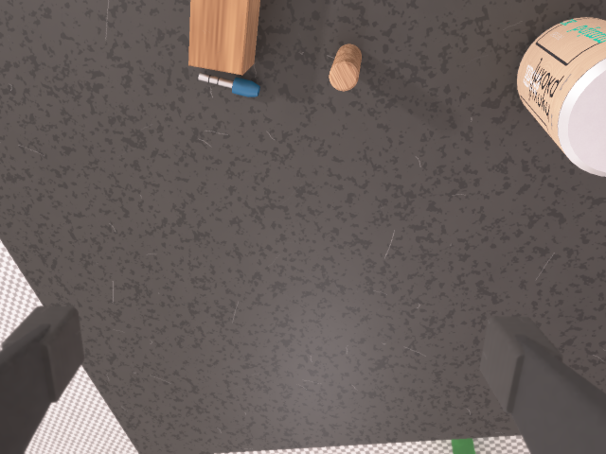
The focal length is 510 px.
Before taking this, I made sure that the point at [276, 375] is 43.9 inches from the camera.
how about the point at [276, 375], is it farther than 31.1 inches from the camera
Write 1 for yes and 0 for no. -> 1
